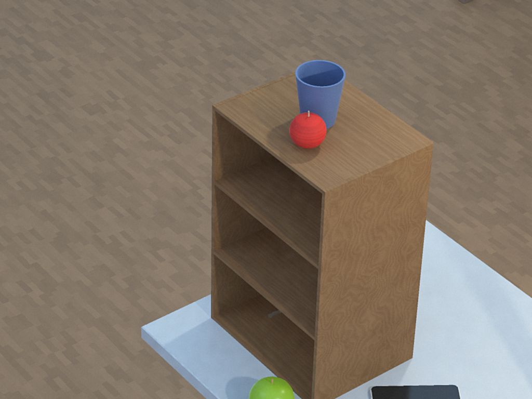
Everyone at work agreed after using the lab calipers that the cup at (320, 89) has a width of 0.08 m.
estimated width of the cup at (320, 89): 0.08 m.
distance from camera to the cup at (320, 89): 3.25 m.
